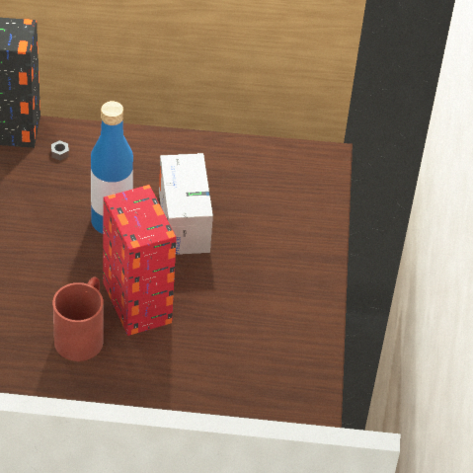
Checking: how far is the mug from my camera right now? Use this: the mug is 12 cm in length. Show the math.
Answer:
Physical span ≈ 12.0 cm, as given
Opposite edges: (76, 282), (79, 360)
Apparent span = √((79 - 76)² + (360 - 282)²) = 78 px
Focal length ≈ 1670 px
Depth = focal length × physical span / apparent span = 1670 × 12.0 / 78 = 256.9 cm
